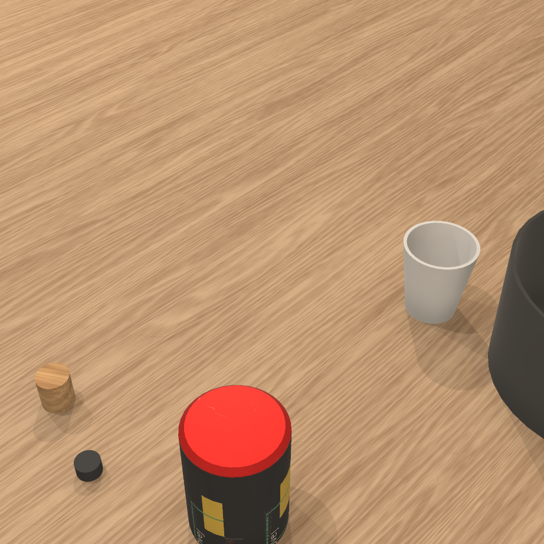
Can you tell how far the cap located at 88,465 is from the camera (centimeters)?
61.8
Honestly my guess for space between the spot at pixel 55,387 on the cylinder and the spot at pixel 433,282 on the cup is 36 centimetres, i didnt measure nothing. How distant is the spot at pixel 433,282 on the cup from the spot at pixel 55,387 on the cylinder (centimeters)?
33.1
